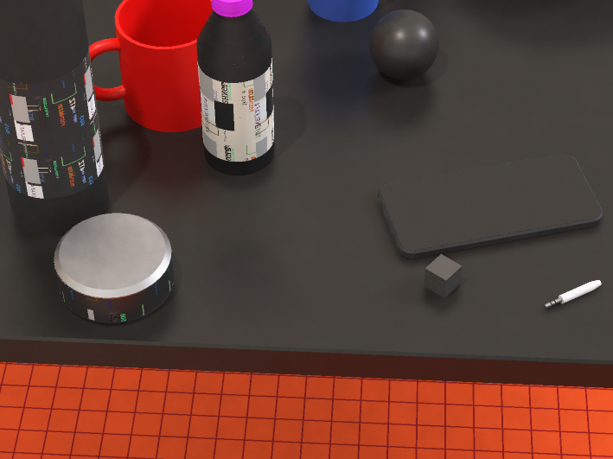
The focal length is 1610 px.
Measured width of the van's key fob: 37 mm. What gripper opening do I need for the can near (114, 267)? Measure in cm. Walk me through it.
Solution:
Depth ≈ 114.9 cm
Opposite edges: (56, 276), (172, 259)
Apparent size = √((172 - 56)² + (276 - 259)²) = 117 px
Real size = depth × apparent size / focal length = 114.9 × 117 / 1610 = 8.3 cm
